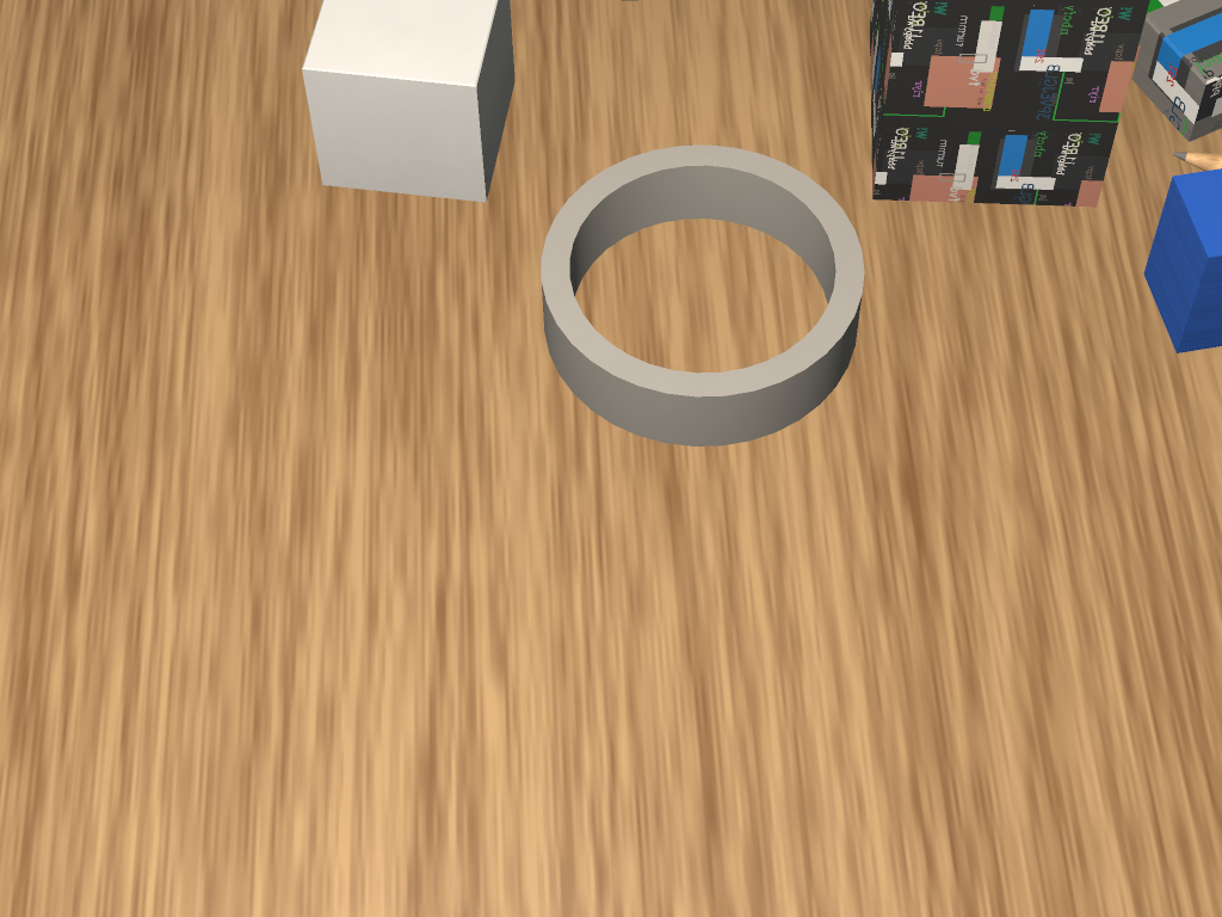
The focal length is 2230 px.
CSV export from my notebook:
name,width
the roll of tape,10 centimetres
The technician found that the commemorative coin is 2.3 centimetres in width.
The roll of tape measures 10 centimetres across.
